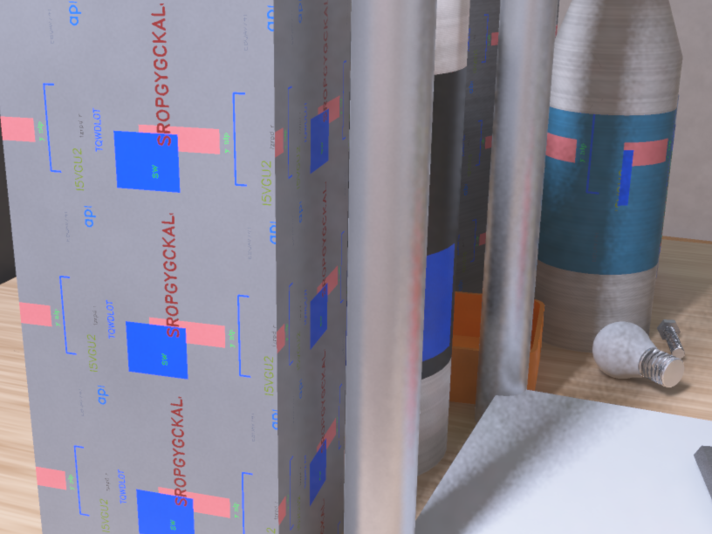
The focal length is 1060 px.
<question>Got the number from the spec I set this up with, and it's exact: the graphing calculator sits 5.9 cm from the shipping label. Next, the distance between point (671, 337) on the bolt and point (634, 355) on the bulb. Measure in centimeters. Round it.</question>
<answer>Point (671, 337) on the bolt and point (634, 355) on the bulb are 6 cm apart.</answer>
